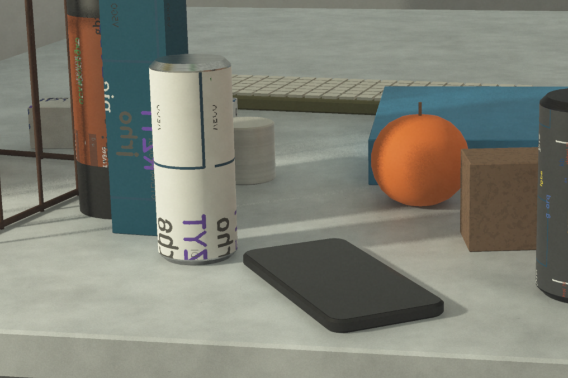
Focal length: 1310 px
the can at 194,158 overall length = 13.8 cm
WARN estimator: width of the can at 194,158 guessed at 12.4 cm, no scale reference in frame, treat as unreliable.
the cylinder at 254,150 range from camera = 106.8 cm
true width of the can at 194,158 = 5.2 cm
